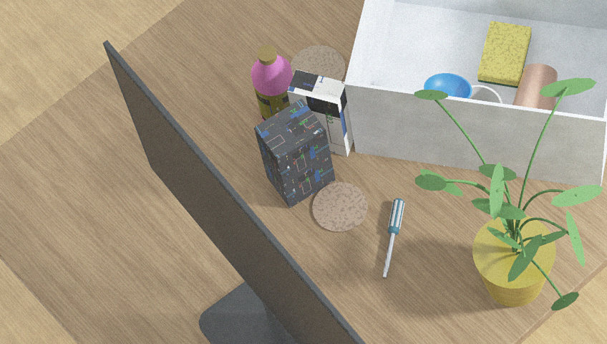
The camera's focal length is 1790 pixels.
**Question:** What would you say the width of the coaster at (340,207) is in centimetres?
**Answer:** 9 centimeters.

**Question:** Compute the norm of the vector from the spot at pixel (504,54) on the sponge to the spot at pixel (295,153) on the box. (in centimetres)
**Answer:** 43 centimeters.

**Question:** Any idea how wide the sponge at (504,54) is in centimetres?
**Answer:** 7 centimeters.

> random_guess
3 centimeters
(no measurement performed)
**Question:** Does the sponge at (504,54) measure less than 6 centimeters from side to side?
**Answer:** No.

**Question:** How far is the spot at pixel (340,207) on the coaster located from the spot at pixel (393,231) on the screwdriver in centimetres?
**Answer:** 10 centimeters.

